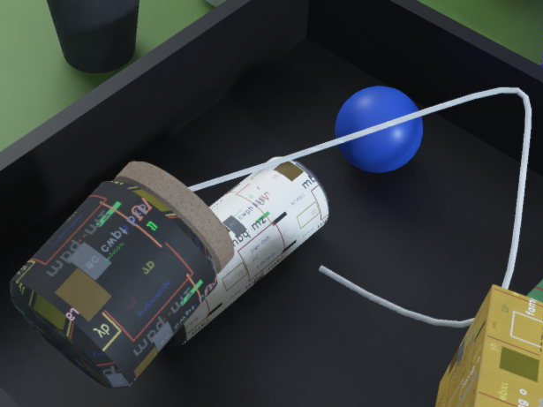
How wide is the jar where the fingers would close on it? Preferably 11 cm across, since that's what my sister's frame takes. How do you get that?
Distance from the camera: about 56.7 cm
Edge pixels: (56, 348), (196, 194)
Size in pixels = sqrt((196 - 56)^2 + (348 - 194)^2) = 208 px
Focal length: about 1110 px
Actual size = distance from the camera * size in pixels / focal length = 56.7 * 208 / 1110 = 10.6 cm
